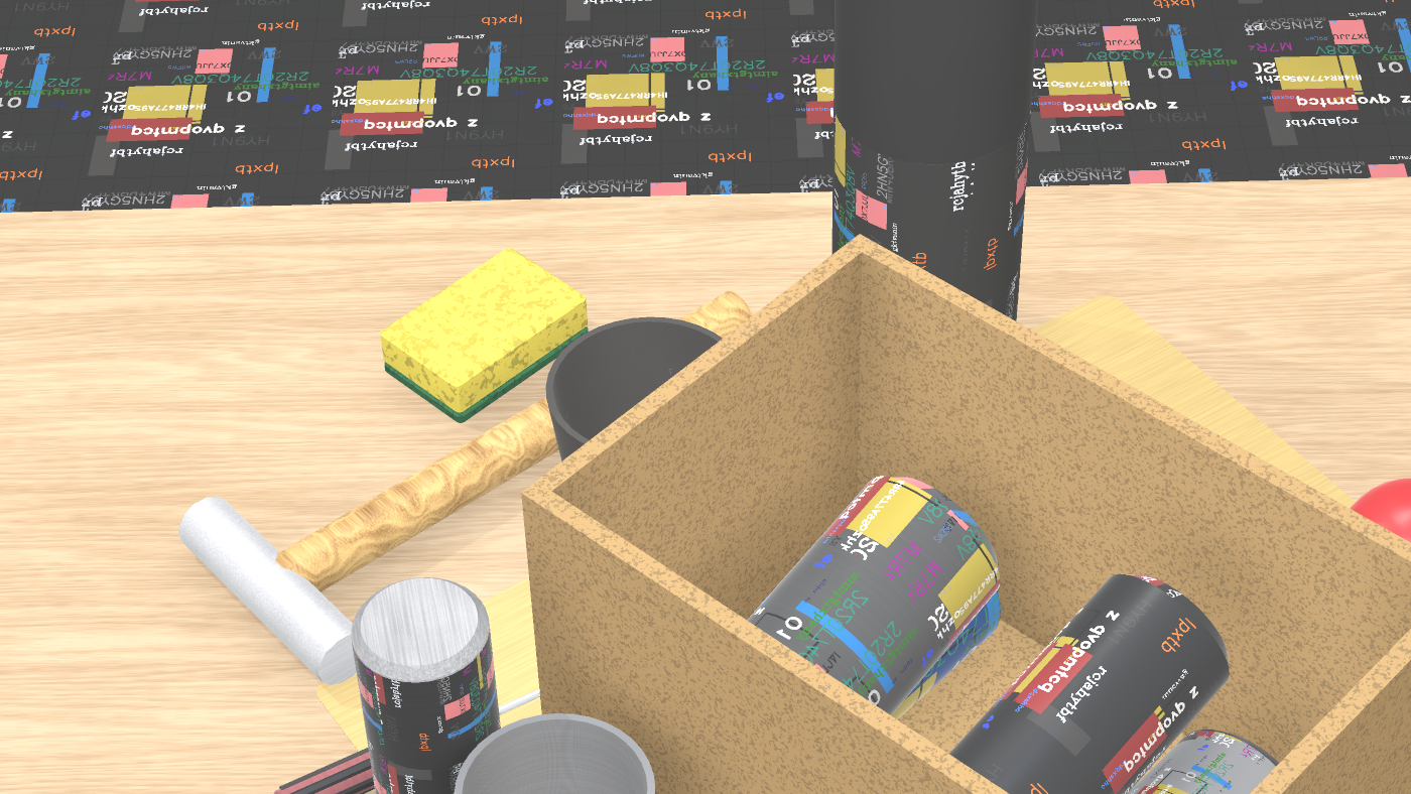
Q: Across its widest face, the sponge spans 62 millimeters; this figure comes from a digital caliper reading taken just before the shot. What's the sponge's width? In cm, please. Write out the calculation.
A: Real span = 6.2 cm (your figure)
There's nothing to calculate: the width is 6.2 cm.
